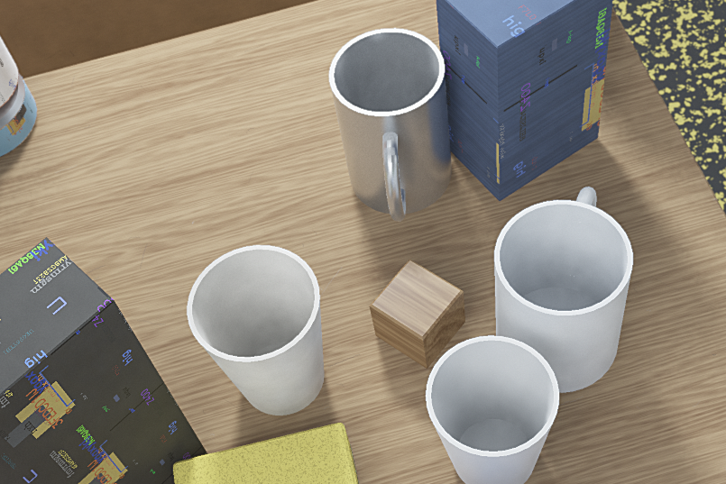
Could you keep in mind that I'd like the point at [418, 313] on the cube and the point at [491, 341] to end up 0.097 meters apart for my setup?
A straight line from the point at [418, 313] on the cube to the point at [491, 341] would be 0.081 meters long.
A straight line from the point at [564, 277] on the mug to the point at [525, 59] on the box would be 0.153 meters long.
